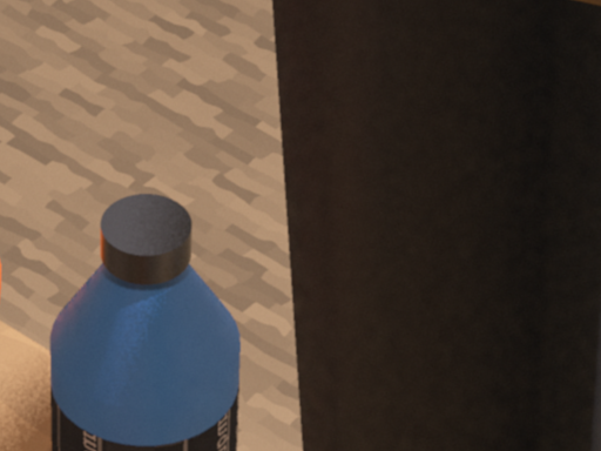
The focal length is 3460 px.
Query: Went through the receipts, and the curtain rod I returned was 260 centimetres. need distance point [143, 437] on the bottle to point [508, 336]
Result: 44.3 centimetres
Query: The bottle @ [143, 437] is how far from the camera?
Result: 115.1 centimetres
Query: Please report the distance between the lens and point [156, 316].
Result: 113.5 centimetres
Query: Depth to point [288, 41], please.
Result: 67.2 centimetres
